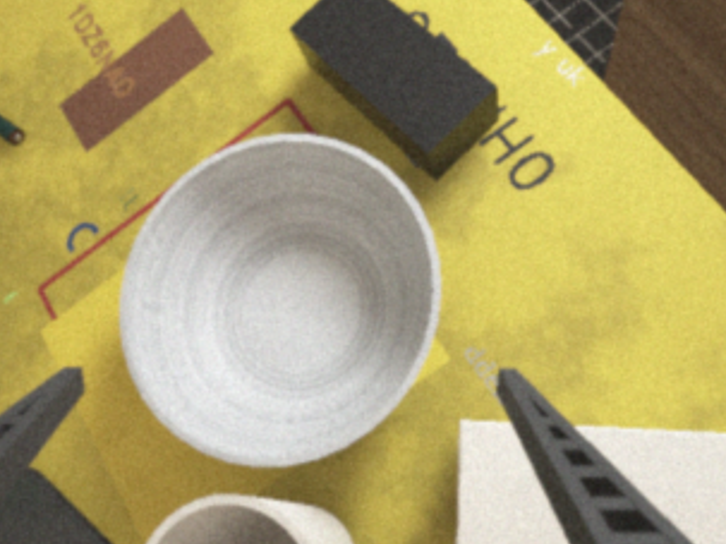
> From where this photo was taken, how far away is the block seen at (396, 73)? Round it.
29 cm.
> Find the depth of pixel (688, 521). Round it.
20 cm.
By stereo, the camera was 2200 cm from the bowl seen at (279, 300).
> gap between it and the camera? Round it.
It looks closer to 30 cm, so I'd double-check that 2200 cm.
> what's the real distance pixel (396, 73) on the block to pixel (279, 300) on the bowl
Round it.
11 cm.
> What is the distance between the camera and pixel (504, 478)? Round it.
22 cm.
